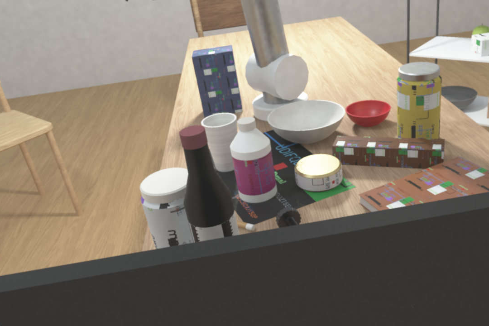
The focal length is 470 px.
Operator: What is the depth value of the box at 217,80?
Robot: 1.171 m.
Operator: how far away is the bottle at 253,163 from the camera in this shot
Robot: 0.789 m.
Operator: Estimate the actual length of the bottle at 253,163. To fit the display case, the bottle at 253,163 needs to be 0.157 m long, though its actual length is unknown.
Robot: 0.15 m.
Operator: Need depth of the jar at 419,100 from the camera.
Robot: 0.88 m.
